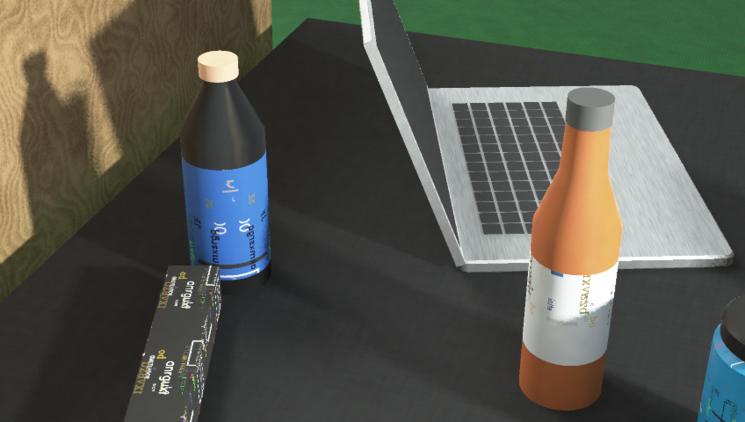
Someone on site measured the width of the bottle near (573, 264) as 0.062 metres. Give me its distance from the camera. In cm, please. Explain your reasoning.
True size = 6.2 cm (given)
Opposite edges: (530, 243), (618, 254)
Size in pixels = √((618 − 530)² + (254 − 243)²) = 89 px
Focal length ≈ 1190 px
Depth = focal length × true size / size in pixels = 1190 × 6.2 / 89 = 82.9 cm
